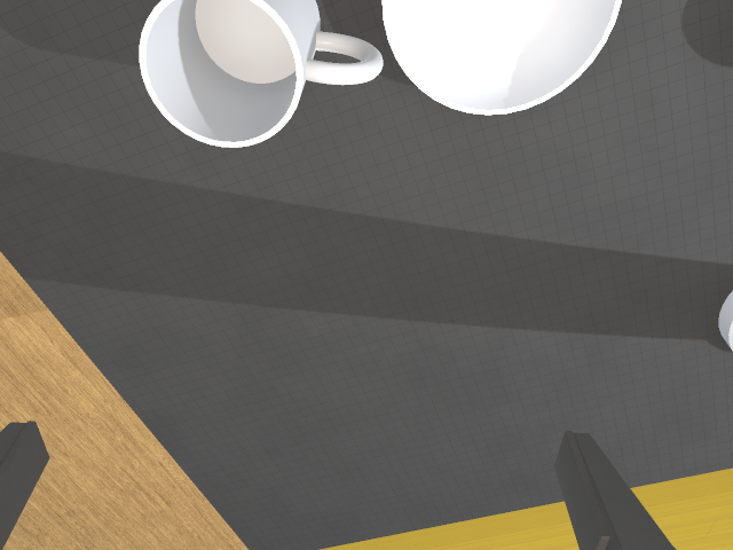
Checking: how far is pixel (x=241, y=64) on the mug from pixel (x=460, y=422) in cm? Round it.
34
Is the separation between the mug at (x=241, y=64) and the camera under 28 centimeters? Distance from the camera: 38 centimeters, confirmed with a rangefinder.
No.
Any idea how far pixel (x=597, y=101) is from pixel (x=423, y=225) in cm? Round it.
14
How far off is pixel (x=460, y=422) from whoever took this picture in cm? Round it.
56
